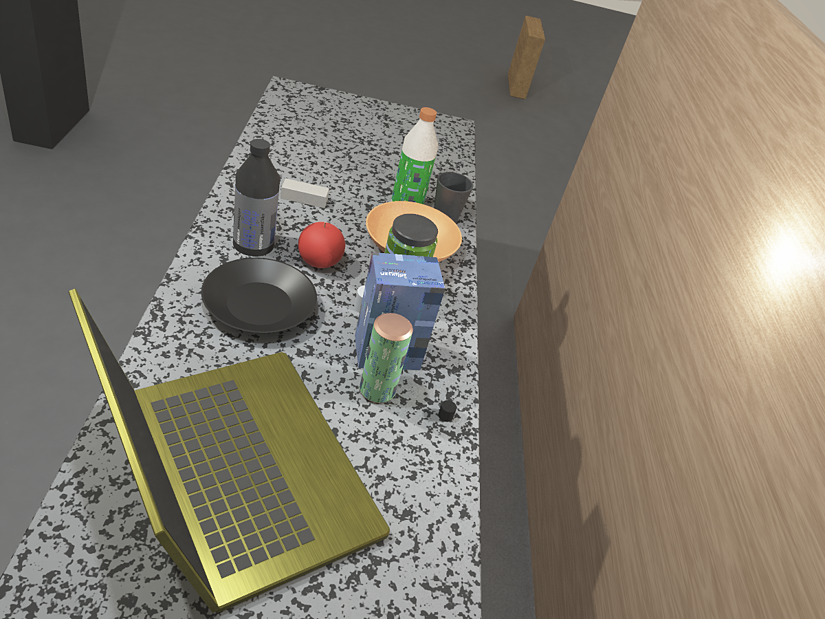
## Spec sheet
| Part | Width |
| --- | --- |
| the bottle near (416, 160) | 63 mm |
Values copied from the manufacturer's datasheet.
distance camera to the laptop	852 mm.
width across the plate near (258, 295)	176 mm.
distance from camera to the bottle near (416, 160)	1292 mm.
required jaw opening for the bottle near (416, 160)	63 mm.
